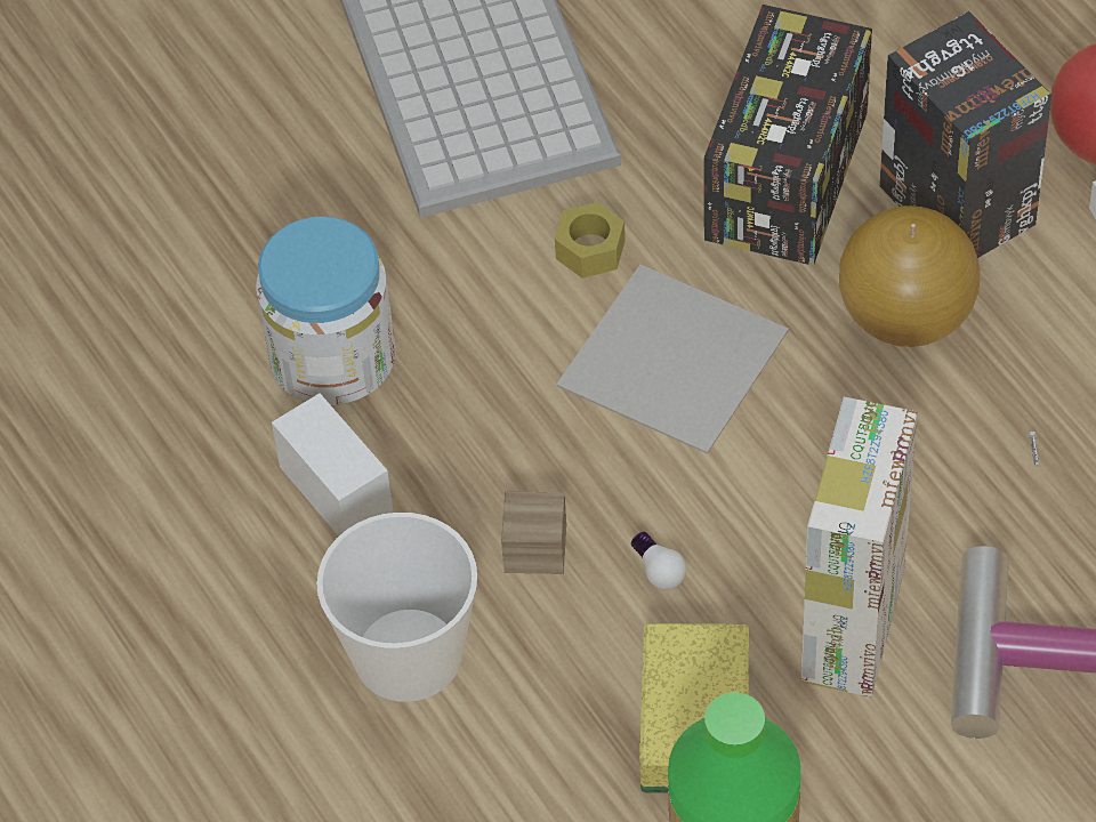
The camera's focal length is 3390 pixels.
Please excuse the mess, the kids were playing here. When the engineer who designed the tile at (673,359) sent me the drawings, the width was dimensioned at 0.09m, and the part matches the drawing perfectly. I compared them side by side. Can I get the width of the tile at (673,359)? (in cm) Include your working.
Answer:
True size = 9.0 cm (as stated)
There's nothing to calculate: the width is 9.0 cm.
